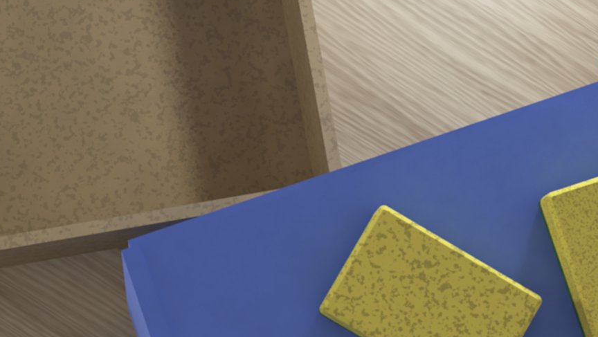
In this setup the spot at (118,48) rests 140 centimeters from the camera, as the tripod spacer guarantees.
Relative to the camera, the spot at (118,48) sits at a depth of 140 centimeters.
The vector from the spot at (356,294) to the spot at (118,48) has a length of 44.8 centimeters.
